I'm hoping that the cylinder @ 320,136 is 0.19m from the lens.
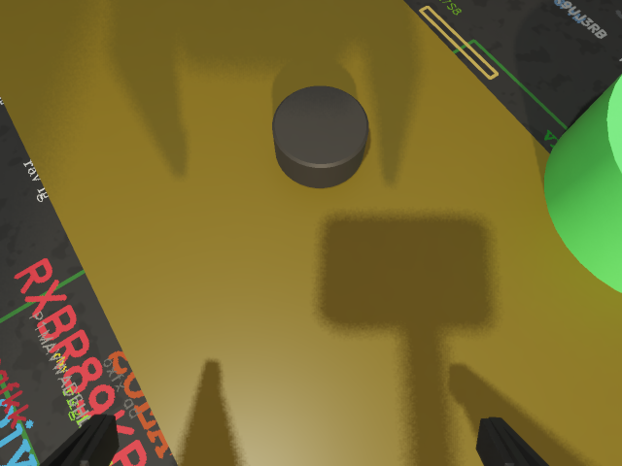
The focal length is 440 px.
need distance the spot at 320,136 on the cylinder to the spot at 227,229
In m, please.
0.06m
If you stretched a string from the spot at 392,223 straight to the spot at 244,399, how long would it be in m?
0.1m
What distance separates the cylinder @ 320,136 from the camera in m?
0.2m
